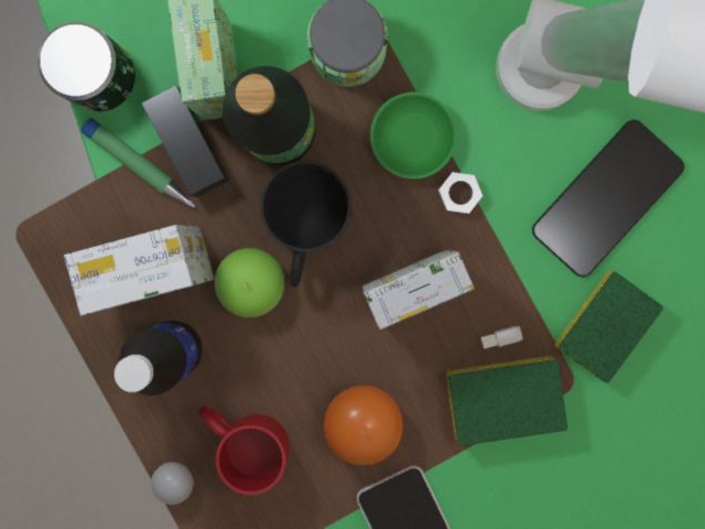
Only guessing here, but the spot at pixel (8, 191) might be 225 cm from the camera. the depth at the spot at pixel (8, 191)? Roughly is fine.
197 cm
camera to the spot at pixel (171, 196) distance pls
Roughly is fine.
124 cm
